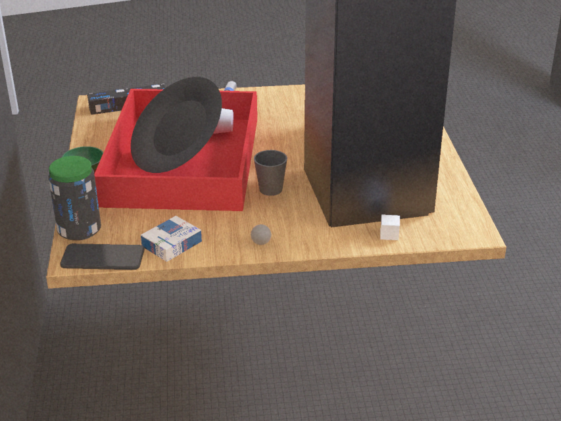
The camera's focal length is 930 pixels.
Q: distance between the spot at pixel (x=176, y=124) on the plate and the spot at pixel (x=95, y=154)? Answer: around 0.21 meters
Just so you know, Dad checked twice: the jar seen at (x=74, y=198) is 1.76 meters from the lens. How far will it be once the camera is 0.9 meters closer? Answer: 0.86 meters
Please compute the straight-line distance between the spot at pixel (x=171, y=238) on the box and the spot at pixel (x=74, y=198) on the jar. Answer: around 0.2 meters
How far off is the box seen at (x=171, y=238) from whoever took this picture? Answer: around 1.77 meters
